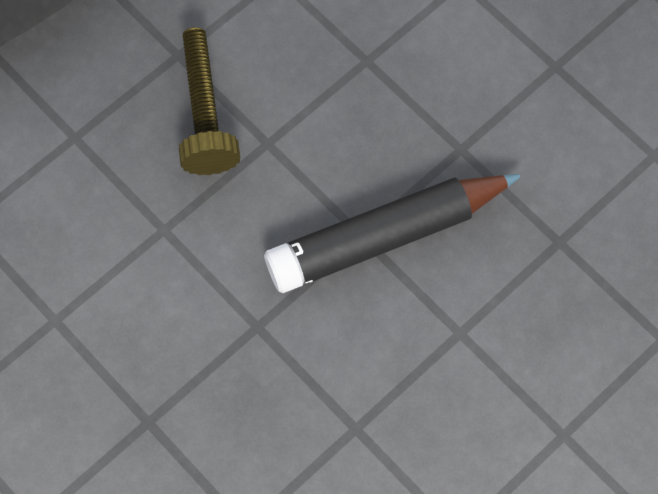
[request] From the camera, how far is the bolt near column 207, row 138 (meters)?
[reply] 0.482
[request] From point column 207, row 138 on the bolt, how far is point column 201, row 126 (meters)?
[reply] 0.01
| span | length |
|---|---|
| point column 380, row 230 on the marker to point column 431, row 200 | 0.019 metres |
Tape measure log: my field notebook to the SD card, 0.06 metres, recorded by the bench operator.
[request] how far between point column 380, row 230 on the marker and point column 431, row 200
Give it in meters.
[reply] 0.019
